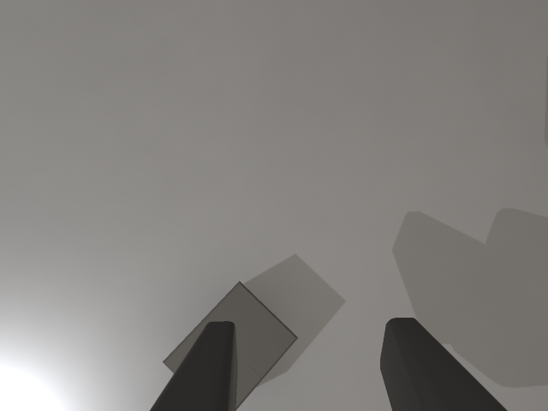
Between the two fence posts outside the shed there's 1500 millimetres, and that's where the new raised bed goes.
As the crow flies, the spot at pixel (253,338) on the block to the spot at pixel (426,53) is 192 millimetres.
